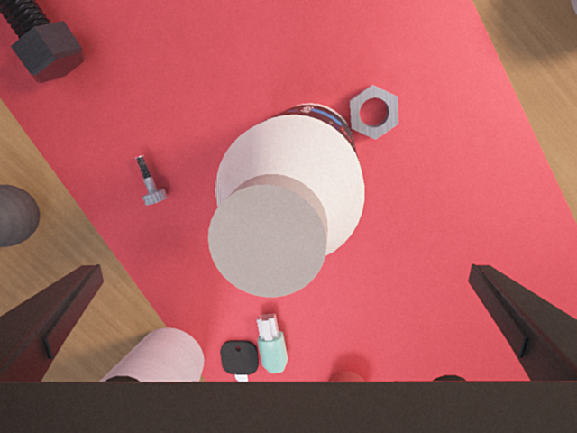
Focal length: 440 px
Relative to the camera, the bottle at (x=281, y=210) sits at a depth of 10.7 centimetres.
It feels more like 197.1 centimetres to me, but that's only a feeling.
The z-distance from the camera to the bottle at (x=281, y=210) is 10.7 centimetres.
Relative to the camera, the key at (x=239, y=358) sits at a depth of 31.1 centimetres.
